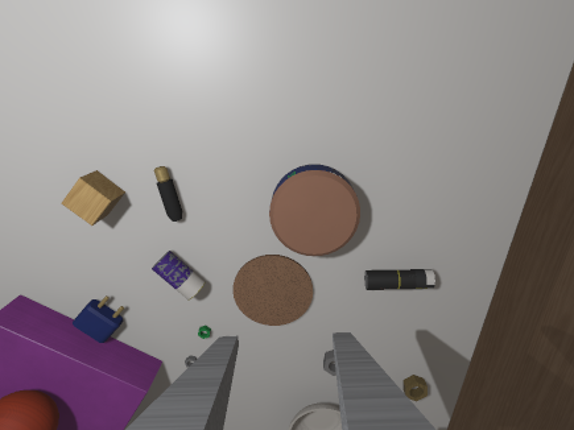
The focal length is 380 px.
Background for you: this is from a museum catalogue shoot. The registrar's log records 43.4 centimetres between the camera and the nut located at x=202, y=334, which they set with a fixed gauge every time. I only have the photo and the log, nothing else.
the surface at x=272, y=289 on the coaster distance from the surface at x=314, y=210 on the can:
11.4 centimetres
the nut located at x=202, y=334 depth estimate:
43.4 centimetres
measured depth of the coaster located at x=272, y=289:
41.1 centimetres
